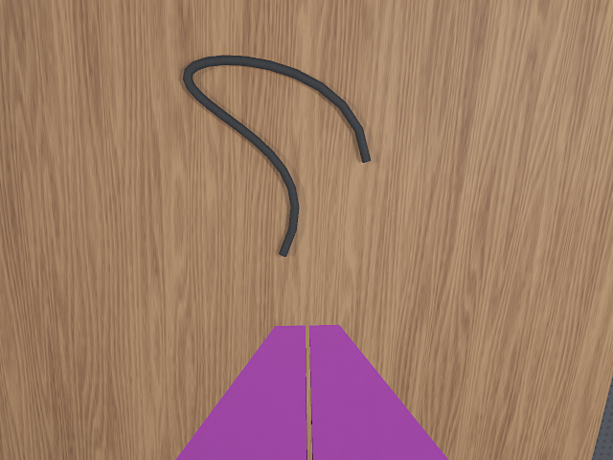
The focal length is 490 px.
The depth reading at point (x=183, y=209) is 34.2 centimetres.
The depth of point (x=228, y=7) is 30.8 centimetres.
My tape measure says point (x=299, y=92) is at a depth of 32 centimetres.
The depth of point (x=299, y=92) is 32 centimetres.
